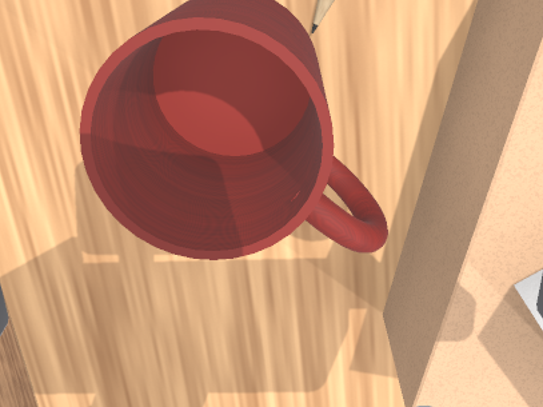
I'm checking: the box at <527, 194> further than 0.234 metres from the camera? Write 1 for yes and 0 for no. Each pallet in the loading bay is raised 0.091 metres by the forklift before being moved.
0.
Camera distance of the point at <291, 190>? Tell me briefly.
The point at <291, 190> is at a depth of 0.189 metres.
